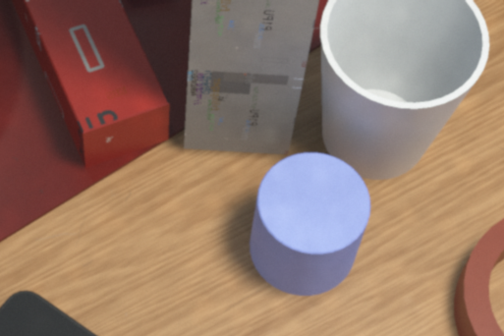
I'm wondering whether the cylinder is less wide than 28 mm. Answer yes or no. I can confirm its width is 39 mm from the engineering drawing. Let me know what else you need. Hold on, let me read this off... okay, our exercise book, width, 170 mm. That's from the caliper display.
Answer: No.
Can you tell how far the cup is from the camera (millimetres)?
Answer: It's 534 mm away.
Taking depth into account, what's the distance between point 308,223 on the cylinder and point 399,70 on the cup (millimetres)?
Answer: 91 mm
